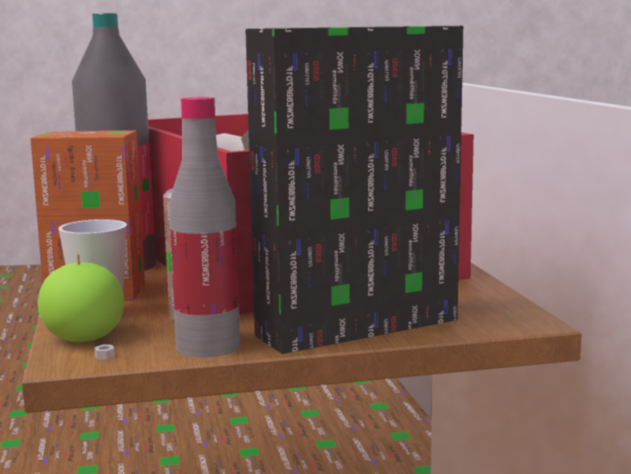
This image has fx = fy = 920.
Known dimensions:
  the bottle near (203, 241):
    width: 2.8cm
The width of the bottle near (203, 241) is 2.8cm.
